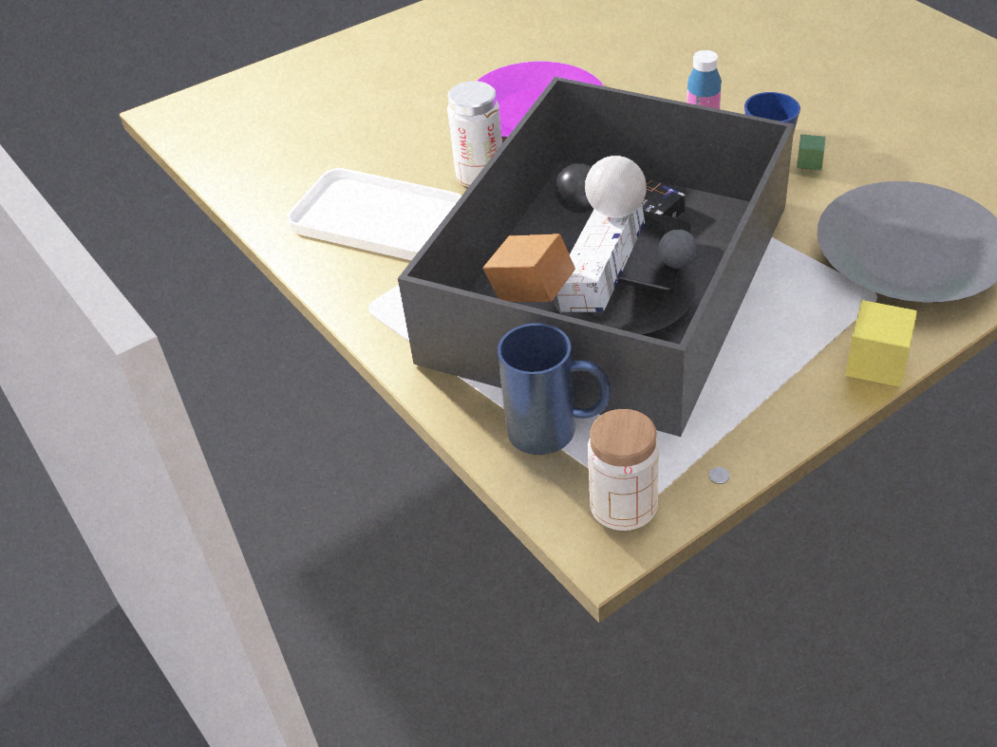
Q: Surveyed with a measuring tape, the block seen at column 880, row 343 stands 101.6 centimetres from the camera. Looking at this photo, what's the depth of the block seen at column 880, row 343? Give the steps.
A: Depth ≈ 101.6 cm (given)
So the depth is 101.6 cm.
